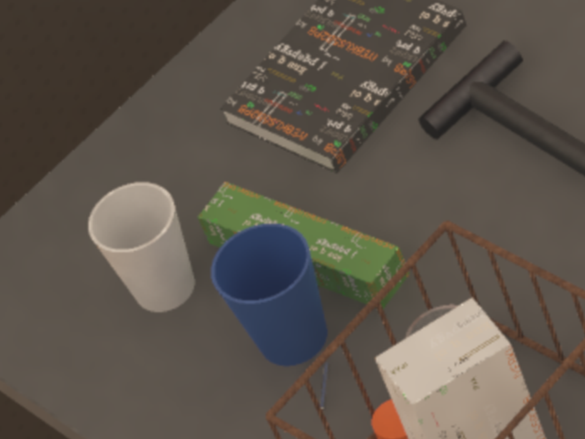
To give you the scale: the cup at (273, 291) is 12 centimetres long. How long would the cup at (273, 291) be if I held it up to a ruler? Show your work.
Physical size = 12.0 cm, as given
No estimate is needed, so the answer is 12.0 cm.
